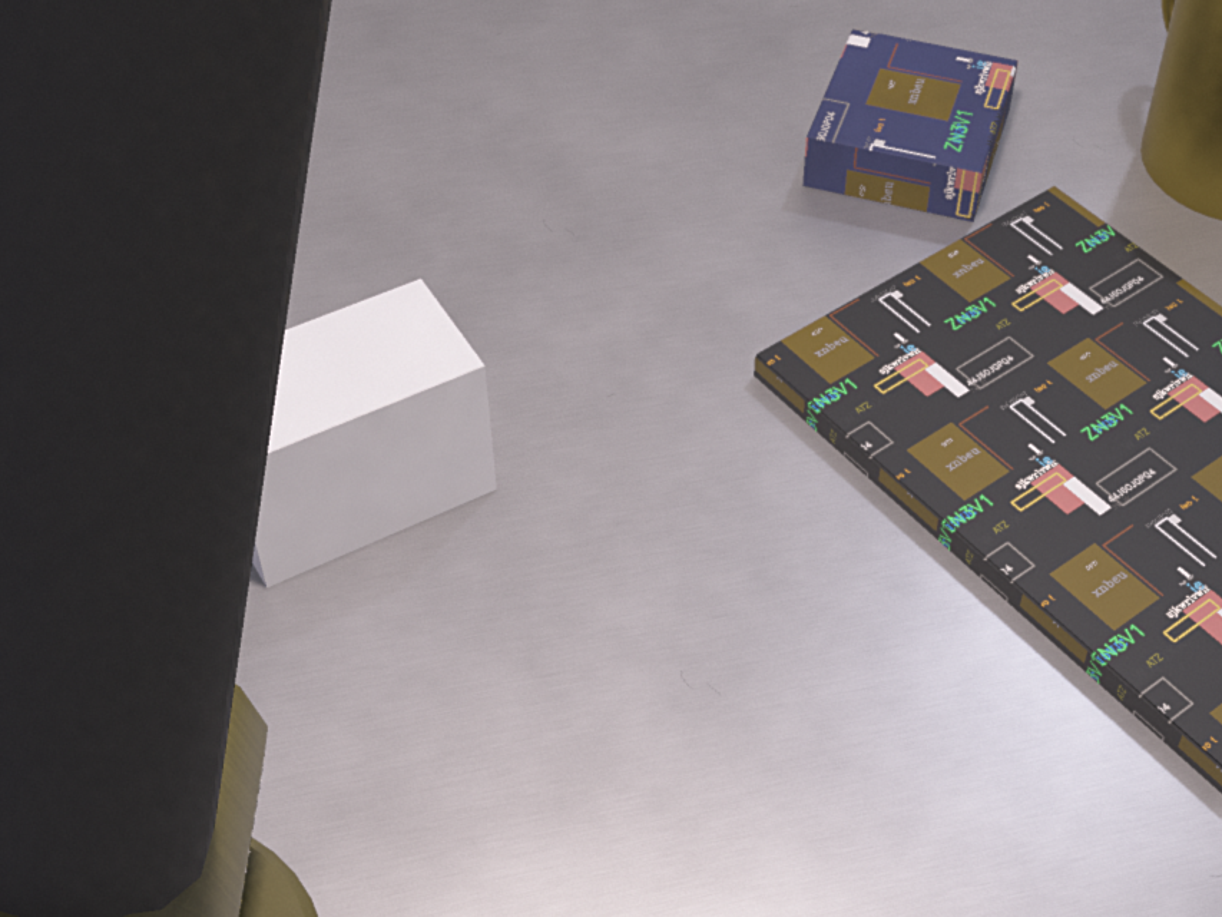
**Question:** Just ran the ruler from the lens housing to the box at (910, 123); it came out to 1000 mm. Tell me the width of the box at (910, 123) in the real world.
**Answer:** 95 mm

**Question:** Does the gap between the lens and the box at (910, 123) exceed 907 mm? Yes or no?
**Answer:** yes

